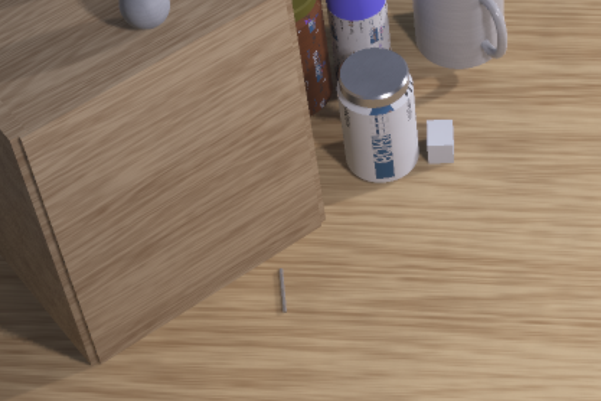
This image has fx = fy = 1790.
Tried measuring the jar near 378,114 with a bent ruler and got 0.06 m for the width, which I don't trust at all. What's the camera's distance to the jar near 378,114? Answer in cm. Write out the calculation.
Actual size ~ 6.8 cm
Edge pixels: (341, 118), (414, 111)
Size in the image = sqrt((414 - 341)**2 + (118 - 111)**2) = 73 px
Depth = focal length * actual size / size in the image = 1790 * 6.8 / 73 = 166.7 cm
